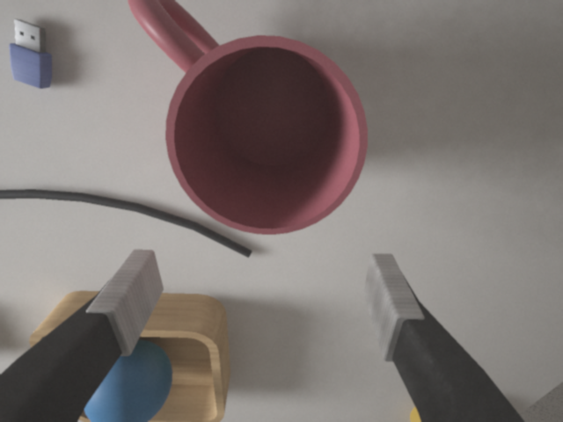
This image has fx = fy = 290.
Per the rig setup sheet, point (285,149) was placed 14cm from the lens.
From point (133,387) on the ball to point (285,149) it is 16cm.
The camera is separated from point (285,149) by 14cm.
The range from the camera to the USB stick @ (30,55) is 12cm.
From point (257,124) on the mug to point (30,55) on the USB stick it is 9cm.
